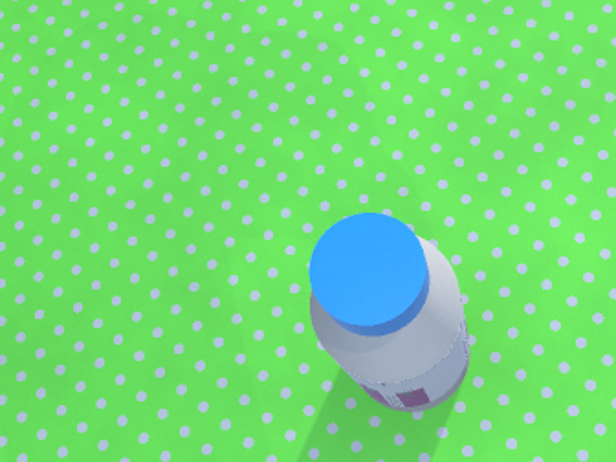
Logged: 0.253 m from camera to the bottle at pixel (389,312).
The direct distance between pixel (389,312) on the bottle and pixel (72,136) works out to 0.249 m.
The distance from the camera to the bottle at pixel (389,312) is 0.253 m.
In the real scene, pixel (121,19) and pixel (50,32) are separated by 0.038 m, point to point.
